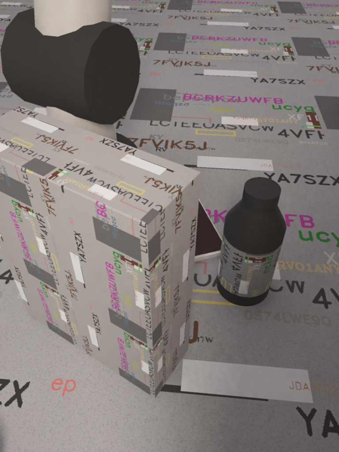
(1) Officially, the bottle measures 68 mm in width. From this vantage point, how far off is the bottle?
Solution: Depth: 438 mm.
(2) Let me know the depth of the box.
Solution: It's 298 mm away.
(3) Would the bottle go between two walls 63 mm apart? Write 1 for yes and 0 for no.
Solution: 0
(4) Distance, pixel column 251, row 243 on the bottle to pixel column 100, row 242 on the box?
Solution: I get 200 mm.
